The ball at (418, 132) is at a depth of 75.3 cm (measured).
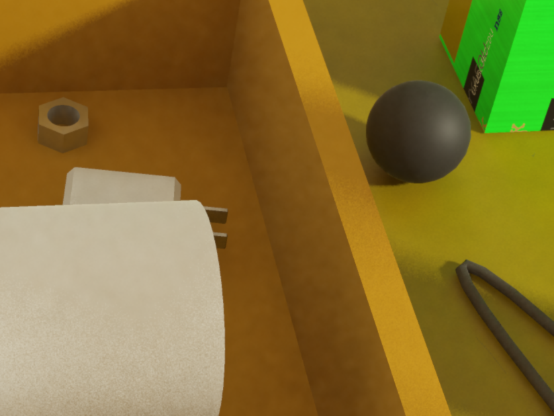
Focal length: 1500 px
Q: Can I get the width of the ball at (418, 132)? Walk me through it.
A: Depth = 75.3 cm (your figure)
Edge pixels: (366, 131), (470, 131)
Size in pixels = 470 − 366 = 104 px
Actual size = depth × size in pixels ÷ focal length = 75.3 × 104 ÷ 1500 = 5.2 cm
